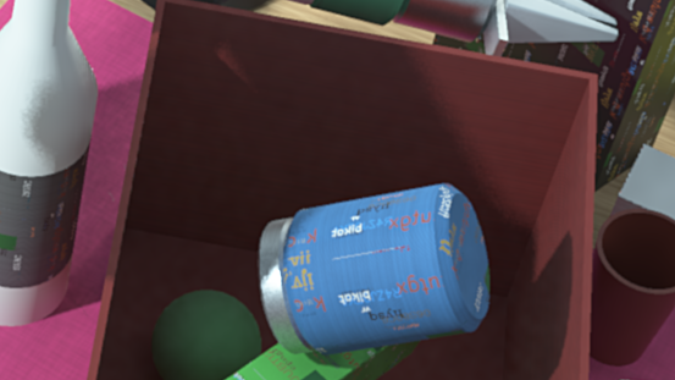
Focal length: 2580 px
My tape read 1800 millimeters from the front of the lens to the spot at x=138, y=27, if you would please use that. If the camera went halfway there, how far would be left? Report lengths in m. 0.9 meters
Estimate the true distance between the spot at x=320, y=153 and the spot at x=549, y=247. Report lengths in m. 0.15 meters
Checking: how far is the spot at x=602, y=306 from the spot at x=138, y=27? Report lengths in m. 0.39 meters
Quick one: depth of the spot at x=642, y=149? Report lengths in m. 1.72 meters
